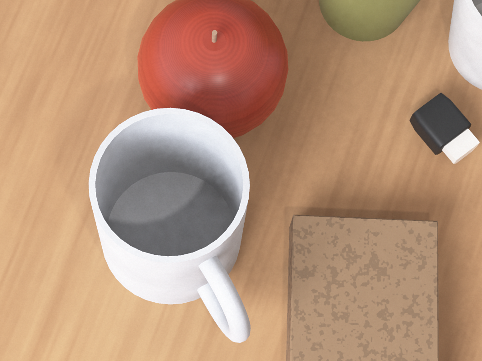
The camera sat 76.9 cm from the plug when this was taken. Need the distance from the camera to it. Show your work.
Depth = 76.9 cm (your figure)
No estimate is needed, so the answer is 76.9 cm.
